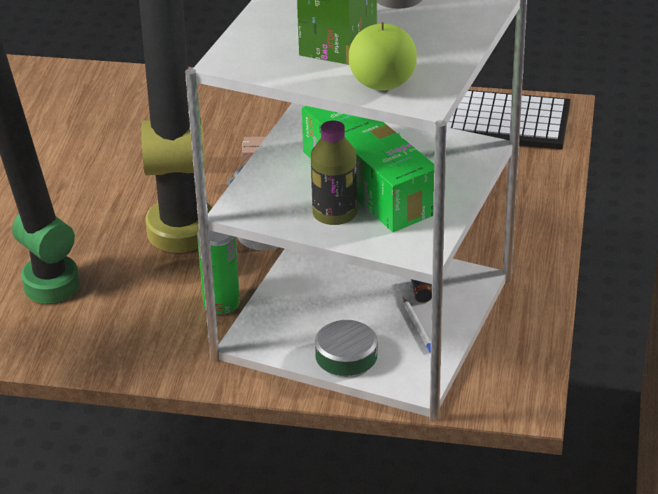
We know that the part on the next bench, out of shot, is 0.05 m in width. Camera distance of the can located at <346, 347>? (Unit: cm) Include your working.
True size ≈ 8.3 cm
Endpoints: (315, 347), (376, 347)
Apparent size = 376 − 315 = 61 px
Focal length ≈ 1740 px
Depth = focal length × true size ÷ apparent size = 1740 × 8.3 ÷ 61 = 236.8 cm
